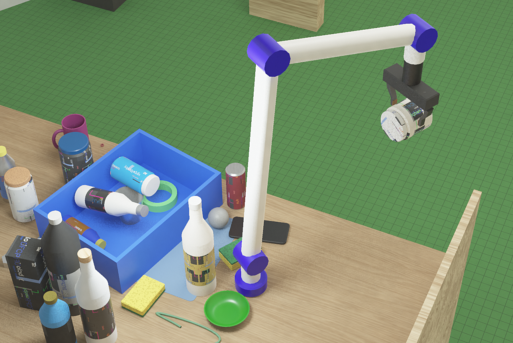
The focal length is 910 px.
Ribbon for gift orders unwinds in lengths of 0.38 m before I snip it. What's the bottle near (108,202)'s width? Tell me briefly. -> 0.06 m or so.
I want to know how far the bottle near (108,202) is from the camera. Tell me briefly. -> About 2.35 m.
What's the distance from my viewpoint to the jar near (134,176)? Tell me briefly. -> Maybe 2.41 m.
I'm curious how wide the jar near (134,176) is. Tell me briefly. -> 0.06 m or so.
